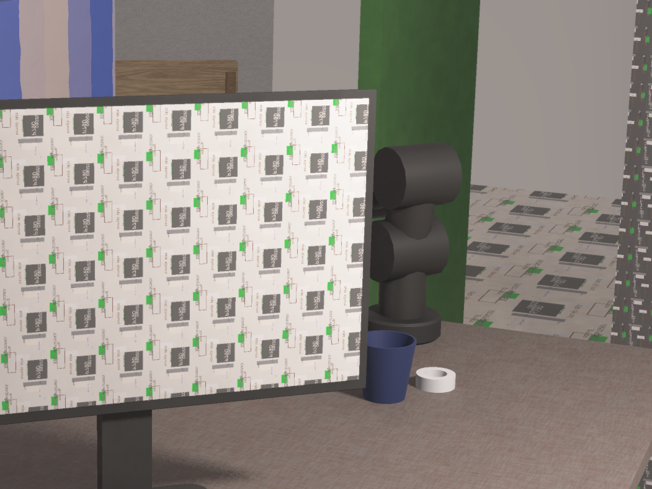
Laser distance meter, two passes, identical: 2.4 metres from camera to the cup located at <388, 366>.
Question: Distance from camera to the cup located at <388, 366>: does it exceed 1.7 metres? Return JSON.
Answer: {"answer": true}

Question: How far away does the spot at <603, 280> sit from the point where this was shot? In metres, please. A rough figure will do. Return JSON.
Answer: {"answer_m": 6.1}

